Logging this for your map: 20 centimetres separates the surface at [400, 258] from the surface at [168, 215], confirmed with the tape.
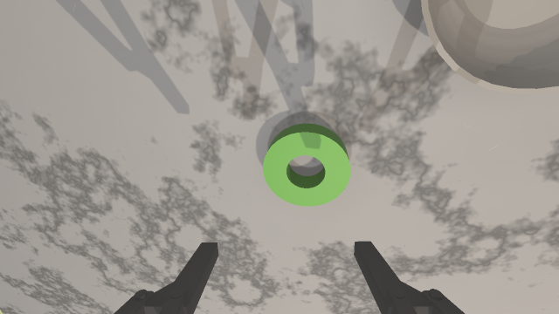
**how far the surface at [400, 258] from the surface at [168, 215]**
Straight line: 20 centimetres.

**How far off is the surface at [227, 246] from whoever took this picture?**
It's 21 centimetres away.

